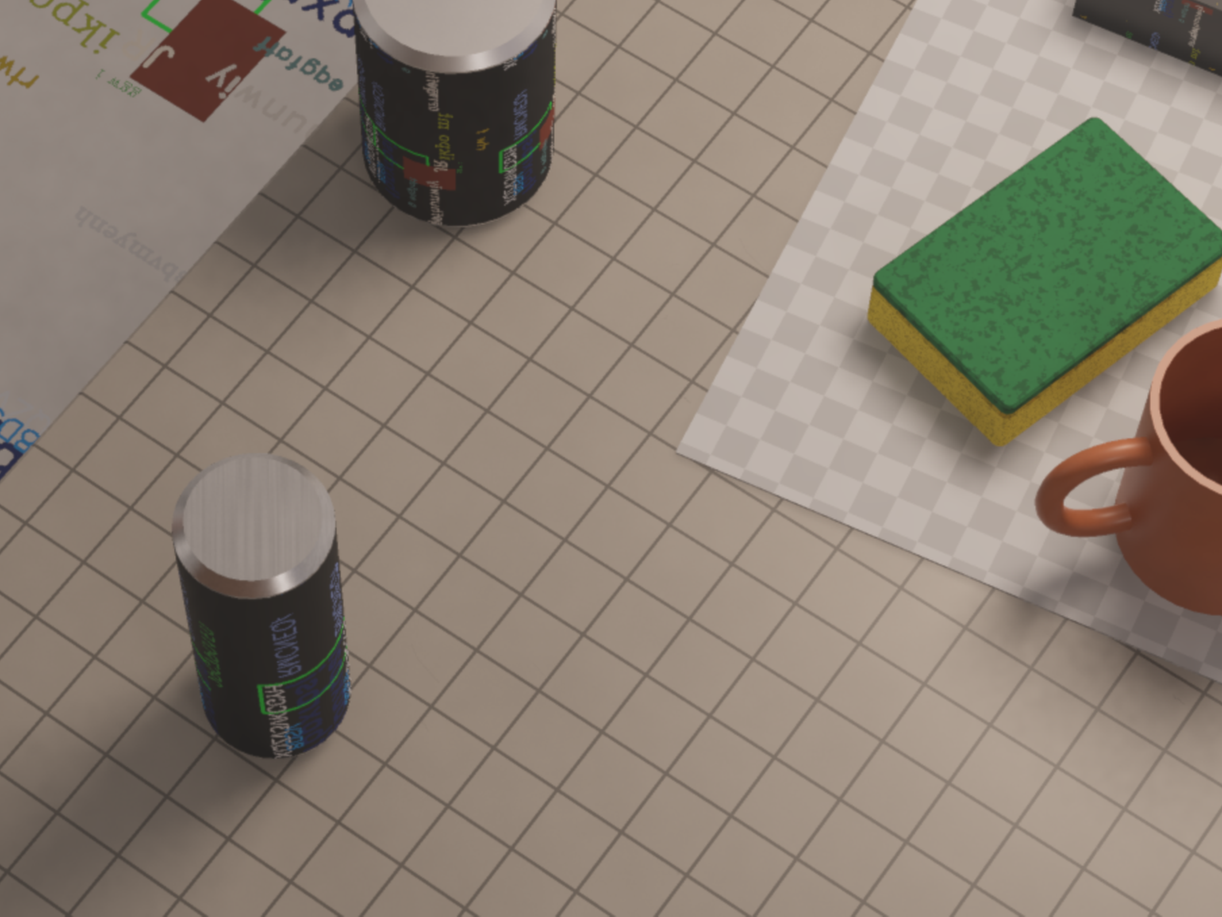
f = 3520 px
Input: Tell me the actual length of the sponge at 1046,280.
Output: around 4.7 inches
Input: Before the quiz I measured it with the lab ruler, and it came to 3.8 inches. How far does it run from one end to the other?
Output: 3.8 inches.
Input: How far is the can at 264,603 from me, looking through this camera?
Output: That's 36.1 inches.
